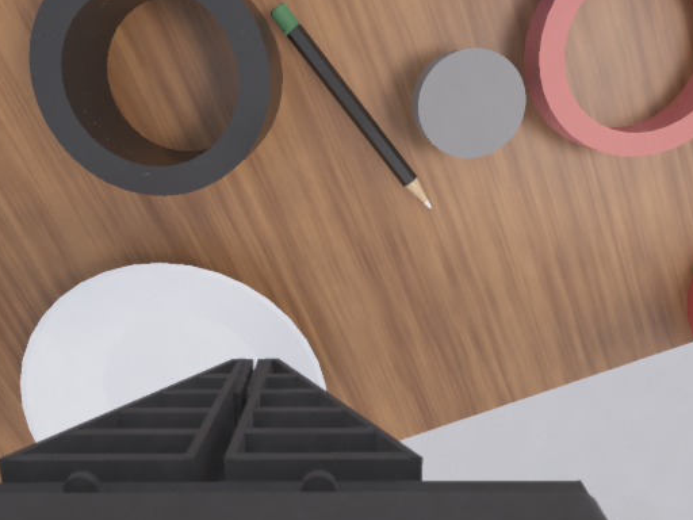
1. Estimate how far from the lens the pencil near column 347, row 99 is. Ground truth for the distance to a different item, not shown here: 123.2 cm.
27.8 cm
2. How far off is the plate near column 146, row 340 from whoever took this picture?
32.7 cm
